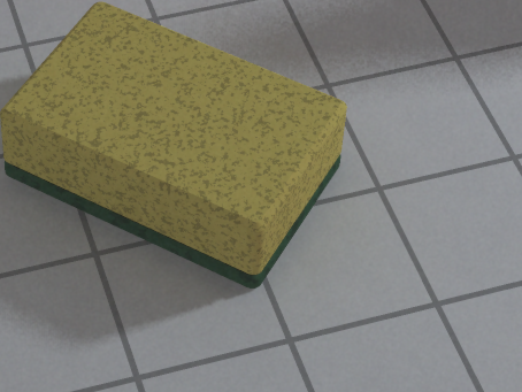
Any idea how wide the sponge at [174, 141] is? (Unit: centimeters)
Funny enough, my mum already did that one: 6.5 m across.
6.5 m can't be right. It looks like about 6.5 centimetres.
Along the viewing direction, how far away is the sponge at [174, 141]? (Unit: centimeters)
52.7 centimetres.
